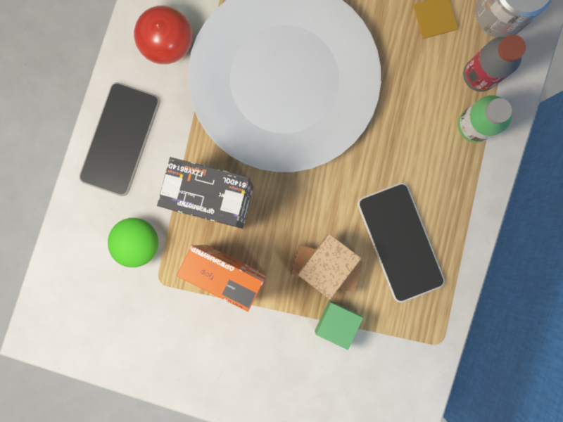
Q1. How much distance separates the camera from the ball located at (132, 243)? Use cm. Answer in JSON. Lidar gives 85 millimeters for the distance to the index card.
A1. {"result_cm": 96.8}

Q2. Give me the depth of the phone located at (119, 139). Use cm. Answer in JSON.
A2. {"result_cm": 103.1}

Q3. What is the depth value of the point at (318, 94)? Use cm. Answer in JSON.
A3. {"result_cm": 103.8}

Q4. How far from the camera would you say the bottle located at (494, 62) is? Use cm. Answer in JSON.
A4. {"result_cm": 92.6}

